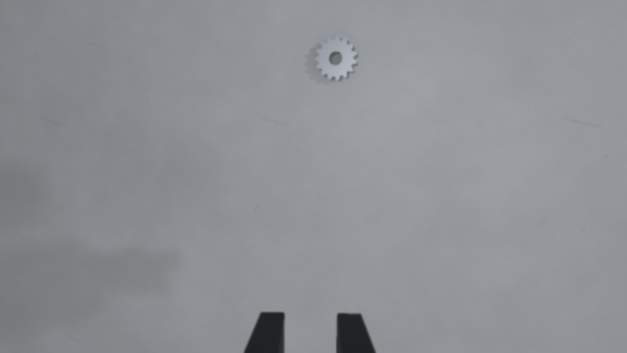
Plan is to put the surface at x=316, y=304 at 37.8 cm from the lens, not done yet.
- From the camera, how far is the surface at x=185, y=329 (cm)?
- About 35.3 cm
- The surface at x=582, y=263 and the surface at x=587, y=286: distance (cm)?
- About 1.7 cm
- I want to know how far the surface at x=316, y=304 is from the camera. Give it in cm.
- About 32.1 cm
